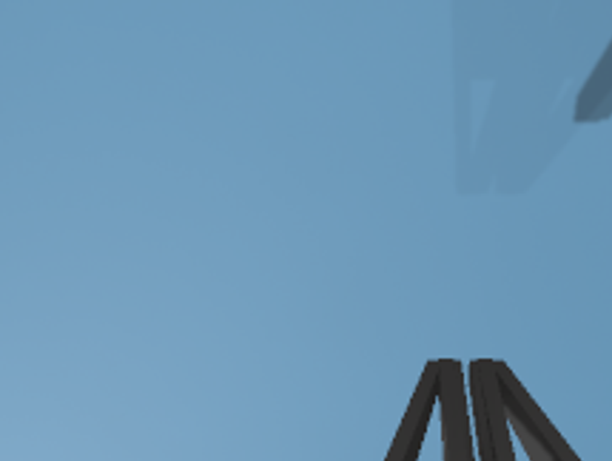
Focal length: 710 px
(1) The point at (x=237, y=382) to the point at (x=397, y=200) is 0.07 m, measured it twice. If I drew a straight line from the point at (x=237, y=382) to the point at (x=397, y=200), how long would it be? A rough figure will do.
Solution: 0.07 m
